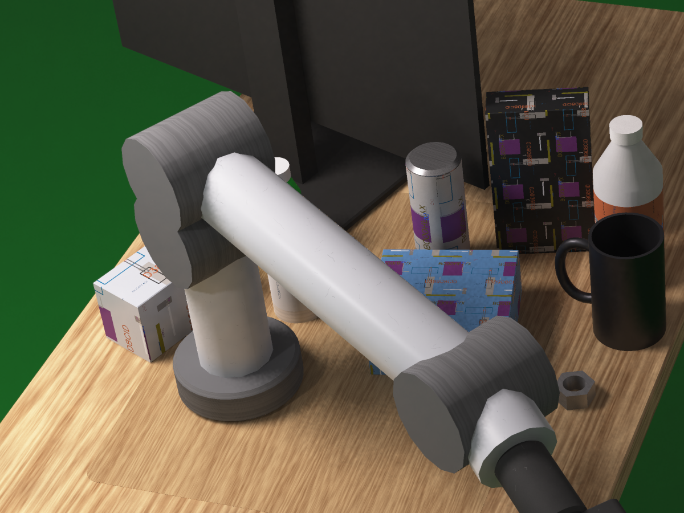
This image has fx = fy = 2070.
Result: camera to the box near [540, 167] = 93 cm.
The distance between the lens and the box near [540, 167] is 93 cm.
